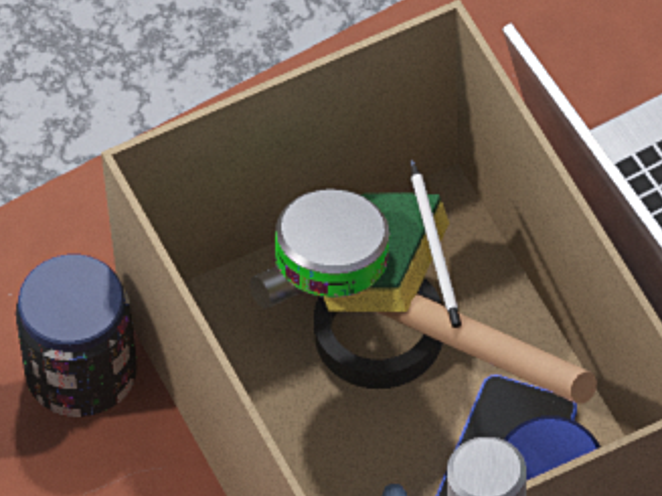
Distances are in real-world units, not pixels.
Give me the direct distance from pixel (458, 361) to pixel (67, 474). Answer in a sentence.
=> Measured point to point, pixel (458, 361) and pixel (67, 474) are 0.32 m apart.
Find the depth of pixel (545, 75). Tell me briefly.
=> The camera is separated from pixel (545, 75) by 3.73 m.
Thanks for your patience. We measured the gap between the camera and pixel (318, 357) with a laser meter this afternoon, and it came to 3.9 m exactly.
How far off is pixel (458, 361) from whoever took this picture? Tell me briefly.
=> The depth of pixel (458, 361) is 3.89 m.
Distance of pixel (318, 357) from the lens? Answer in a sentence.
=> Relative to the camera, pixel (318, 357) sits at a depth of 3.9 m.
